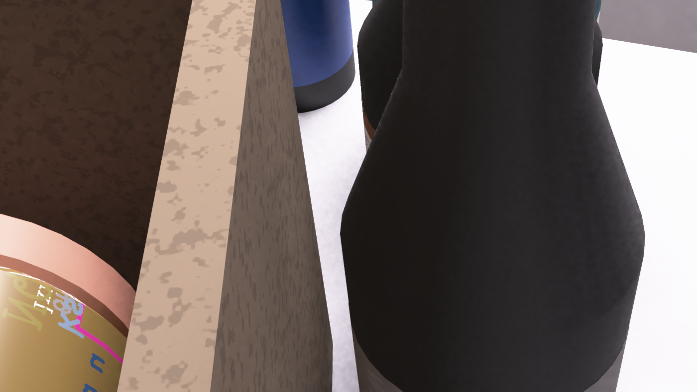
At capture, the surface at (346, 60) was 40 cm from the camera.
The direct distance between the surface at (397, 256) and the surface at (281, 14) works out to 8.4 cm.
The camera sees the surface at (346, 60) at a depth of 40 cm.
